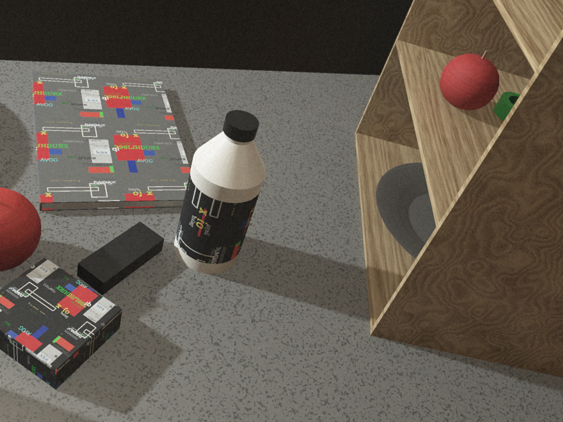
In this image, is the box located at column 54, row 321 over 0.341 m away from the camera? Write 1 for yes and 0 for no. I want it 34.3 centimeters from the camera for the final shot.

1

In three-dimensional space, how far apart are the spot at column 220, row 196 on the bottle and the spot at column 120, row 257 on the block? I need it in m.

0.118

